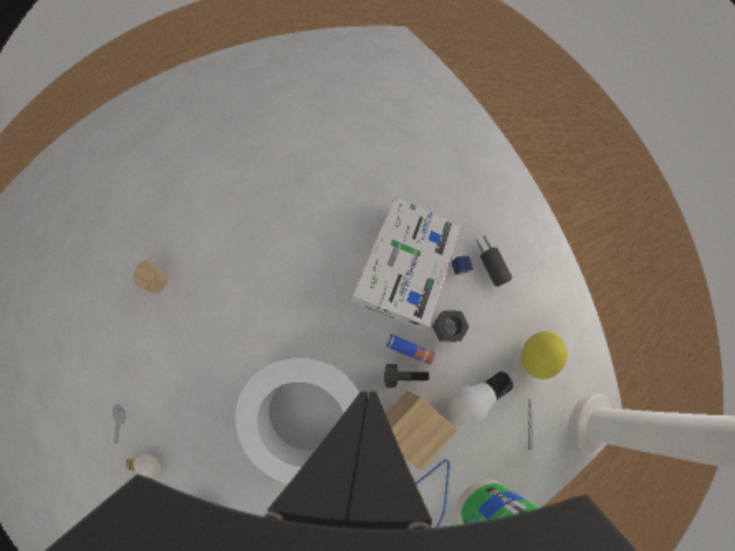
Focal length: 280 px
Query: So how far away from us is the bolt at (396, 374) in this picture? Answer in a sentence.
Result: It's roughly 248 mm from the lens.
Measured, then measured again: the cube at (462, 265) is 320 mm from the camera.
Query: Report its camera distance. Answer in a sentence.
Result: The camera is 320 mm from the cube at (462, 265).
